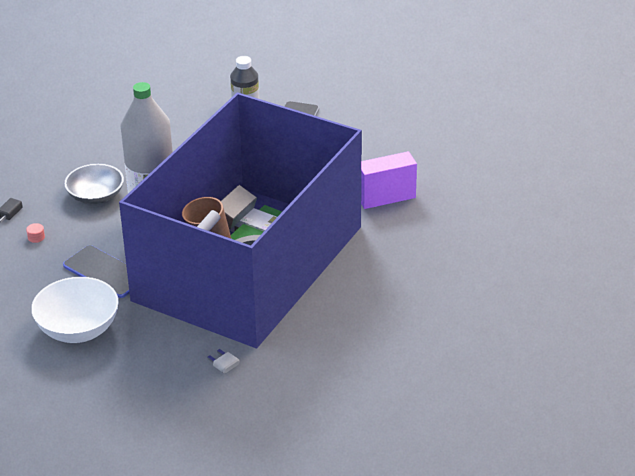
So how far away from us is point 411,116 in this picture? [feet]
10.4
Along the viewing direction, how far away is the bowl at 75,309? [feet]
8.9
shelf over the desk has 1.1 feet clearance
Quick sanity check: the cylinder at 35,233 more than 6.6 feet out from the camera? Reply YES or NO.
YES
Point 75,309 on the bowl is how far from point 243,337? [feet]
1
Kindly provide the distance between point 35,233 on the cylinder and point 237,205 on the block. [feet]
1.2
